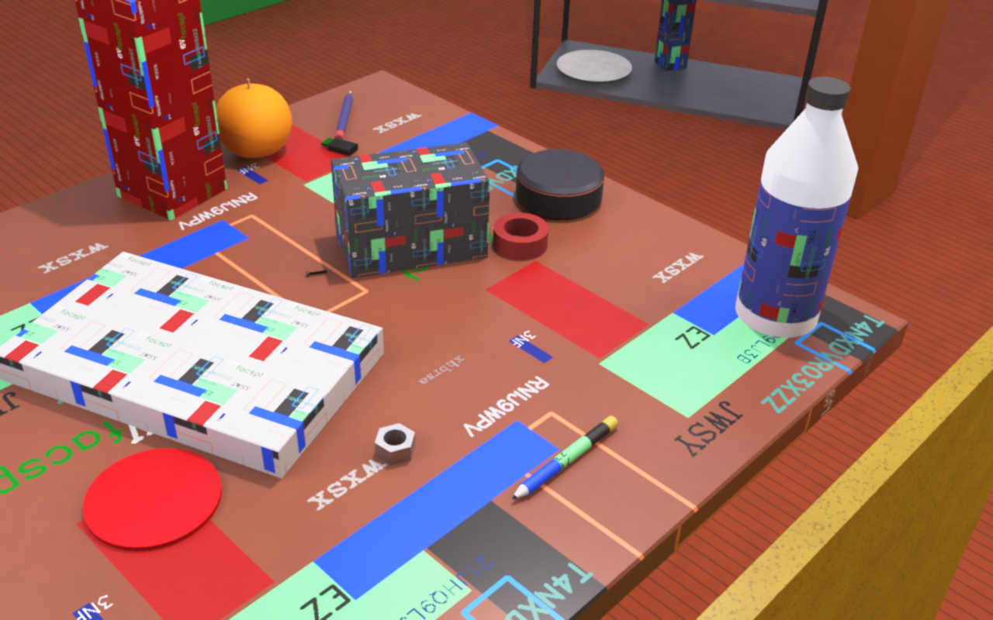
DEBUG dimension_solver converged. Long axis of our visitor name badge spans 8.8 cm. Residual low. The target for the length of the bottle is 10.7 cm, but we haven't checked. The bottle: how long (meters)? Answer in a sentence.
It's 0.215 m long.
